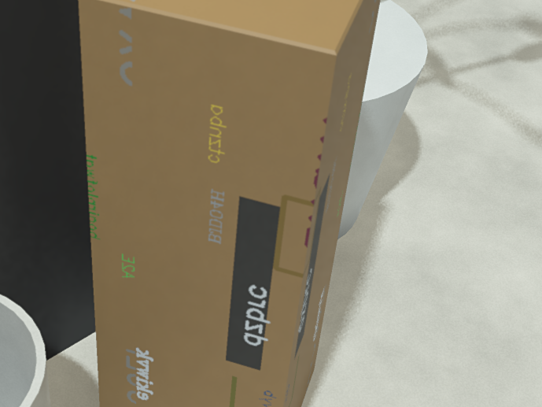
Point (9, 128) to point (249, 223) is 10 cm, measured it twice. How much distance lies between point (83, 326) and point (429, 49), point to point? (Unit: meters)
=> 0.322 m.
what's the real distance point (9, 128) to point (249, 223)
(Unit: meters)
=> 0.1 m.
